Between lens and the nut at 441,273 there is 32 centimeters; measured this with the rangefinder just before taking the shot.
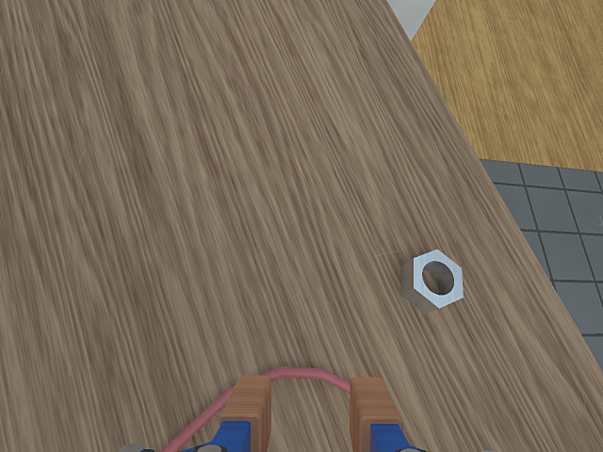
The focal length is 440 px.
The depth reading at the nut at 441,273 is 32 centimeters.
